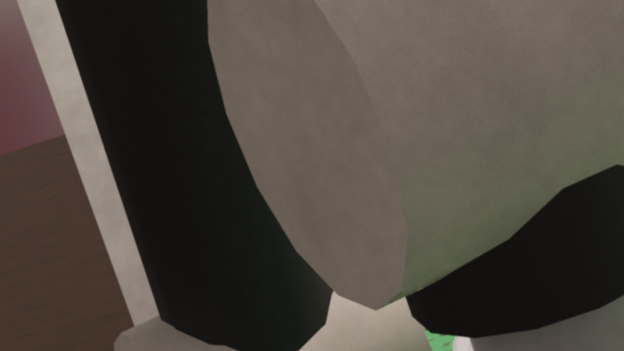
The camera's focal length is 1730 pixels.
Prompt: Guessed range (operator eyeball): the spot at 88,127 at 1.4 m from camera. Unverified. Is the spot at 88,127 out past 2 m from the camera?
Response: Nope

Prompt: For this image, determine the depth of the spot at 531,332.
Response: ~0.495 m

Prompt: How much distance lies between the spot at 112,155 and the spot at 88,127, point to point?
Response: ~0.88 m

